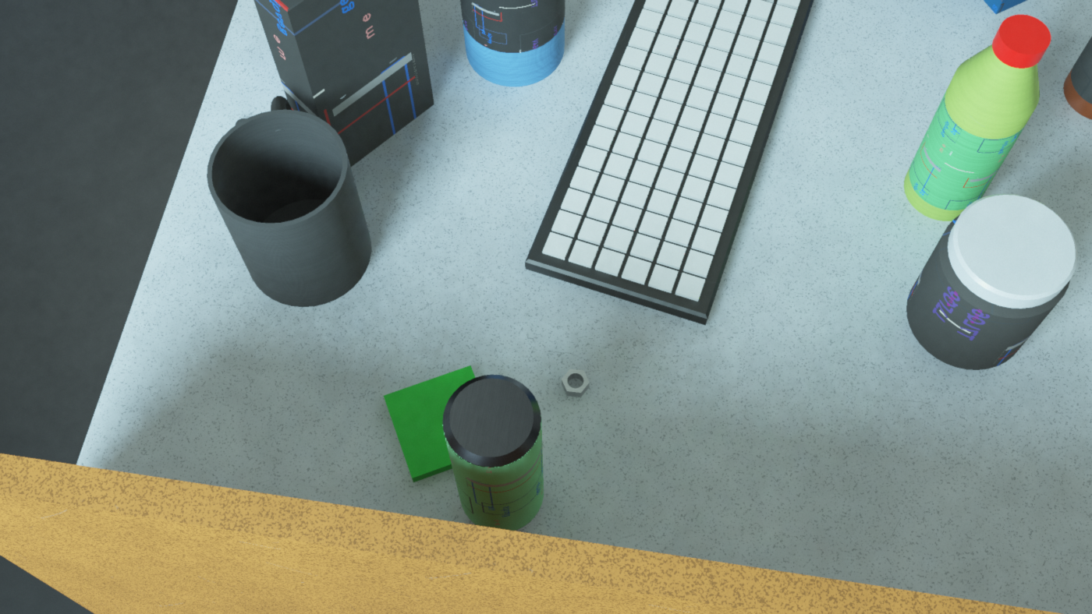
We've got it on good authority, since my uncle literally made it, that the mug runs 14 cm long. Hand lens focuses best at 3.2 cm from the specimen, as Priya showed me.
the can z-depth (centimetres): 65.3
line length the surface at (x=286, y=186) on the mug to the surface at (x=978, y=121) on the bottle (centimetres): 47.9
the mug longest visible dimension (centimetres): 14
